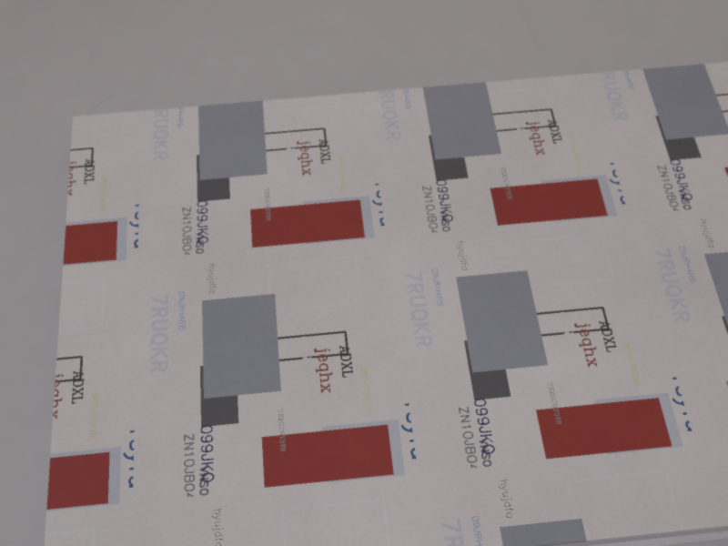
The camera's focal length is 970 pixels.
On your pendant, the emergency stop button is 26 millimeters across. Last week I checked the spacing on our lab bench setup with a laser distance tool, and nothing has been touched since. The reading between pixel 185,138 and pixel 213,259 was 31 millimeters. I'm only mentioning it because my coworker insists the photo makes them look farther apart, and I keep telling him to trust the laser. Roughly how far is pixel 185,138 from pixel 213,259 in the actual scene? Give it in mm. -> 31 millimeters
